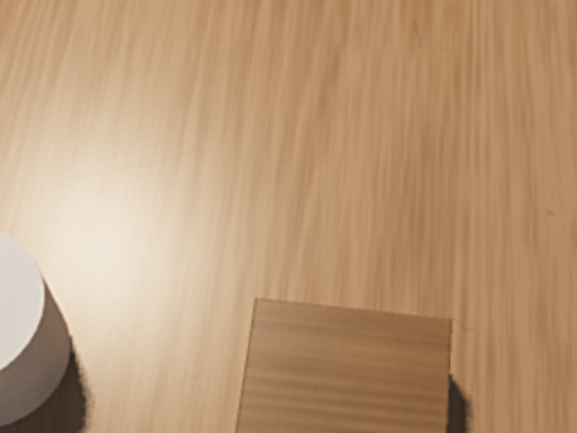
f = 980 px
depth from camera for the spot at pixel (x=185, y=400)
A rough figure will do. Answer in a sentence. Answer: Relative to the camera, the spot at pixel (x=185, y=400) sits at a depth of 25 centimeters.
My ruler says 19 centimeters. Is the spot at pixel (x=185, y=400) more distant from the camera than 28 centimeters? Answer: no
